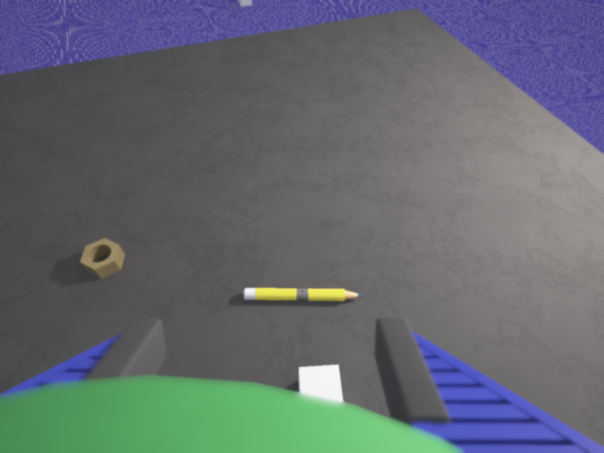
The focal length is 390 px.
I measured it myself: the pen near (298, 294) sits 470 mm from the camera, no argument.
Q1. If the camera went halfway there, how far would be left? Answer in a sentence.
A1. That comes to 235 mm.

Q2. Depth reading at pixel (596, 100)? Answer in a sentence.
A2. The camera is separated from pixel (596, 100) by 2316 mm.

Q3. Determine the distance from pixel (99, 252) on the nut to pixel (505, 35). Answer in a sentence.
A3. Going straight from pixel (99, 252) on the nut to pixel (505, 35) covers 3220 mm.

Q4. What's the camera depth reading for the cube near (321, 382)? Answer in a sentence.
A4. The cube near (321, 382) is at a depth of 380 mm.

